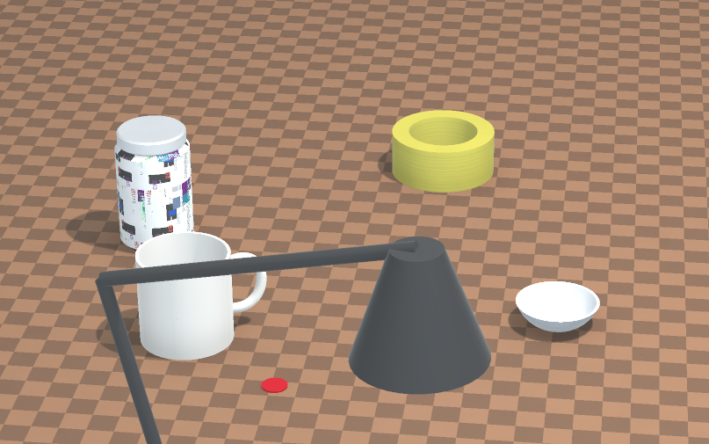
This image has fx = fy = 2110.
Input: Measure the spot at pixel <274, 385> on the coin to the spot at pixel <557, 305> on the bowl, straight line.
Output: 1 ft
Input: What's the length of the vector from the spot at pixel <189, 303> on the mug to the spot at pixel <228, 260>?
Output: 1.3 ft
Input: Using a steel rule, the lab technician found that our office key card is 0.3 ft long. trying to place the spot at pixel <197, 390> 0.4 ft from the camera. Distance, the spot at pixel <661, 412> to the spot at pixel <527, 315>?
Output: 0.6 ft
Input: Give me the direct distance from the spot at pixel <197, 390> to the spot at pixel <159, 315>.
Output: 0.3 ft
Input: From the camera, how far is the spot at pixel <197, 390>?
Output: 6.4 ft
